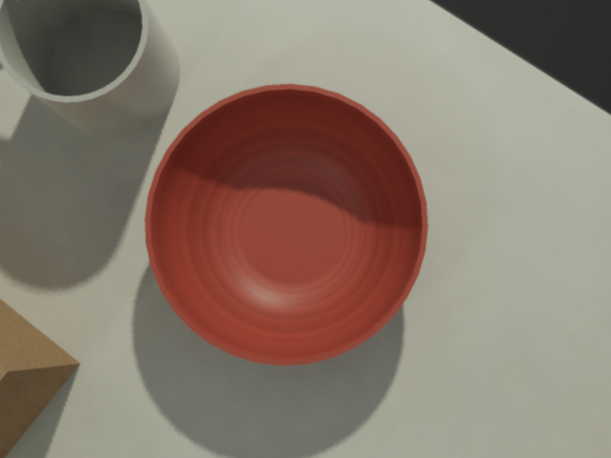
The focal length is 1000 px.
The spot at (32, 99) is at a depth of 60 cm.
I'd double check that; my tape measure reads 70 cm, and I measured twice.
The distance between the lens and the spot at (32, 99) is 70 cm.
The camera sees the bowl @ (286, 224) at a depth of 68 cm.
